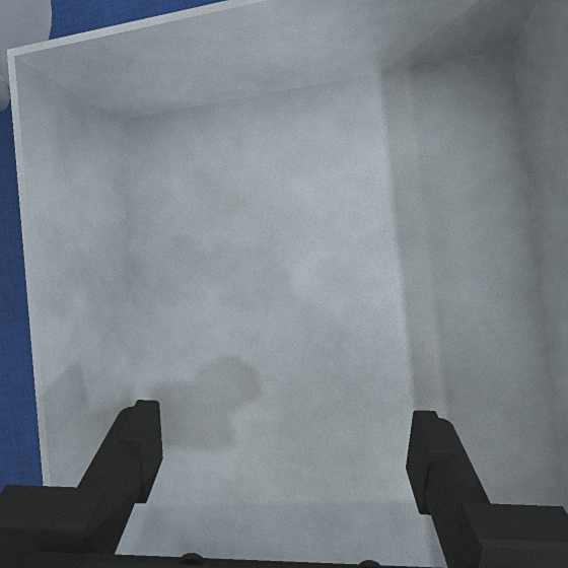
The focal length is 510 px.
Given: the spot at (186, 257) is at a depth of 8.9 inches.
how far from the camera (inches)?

8.9

